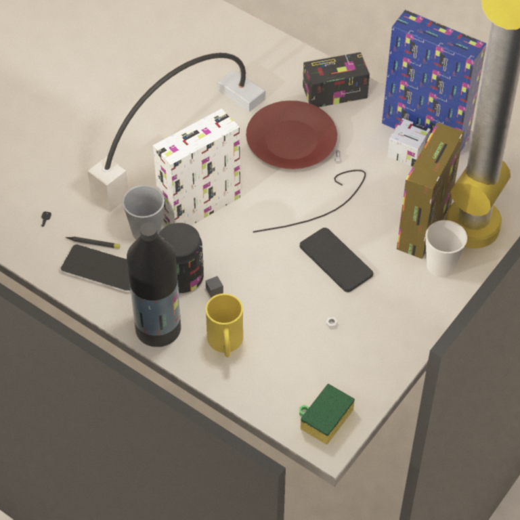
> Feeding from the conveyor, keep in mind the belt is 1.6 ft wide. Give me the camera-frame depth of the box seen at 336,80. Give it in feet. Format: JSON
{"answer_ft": 10}
